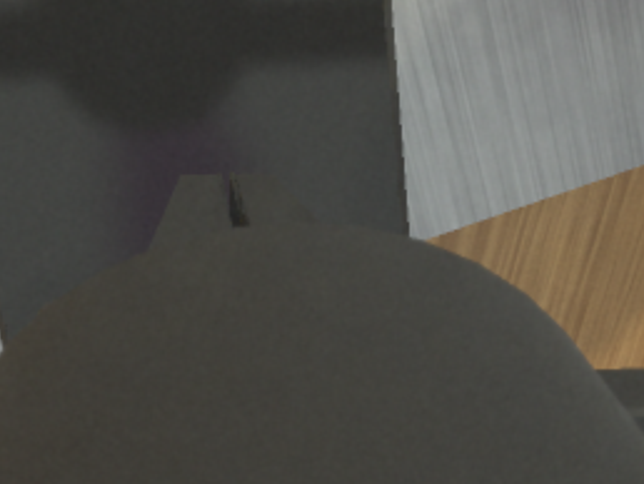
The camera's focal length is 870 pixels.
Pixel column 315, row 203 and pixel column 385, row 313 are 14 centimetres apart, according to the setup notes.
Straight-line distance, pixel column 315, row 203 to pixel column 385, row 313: 14 centimetres.
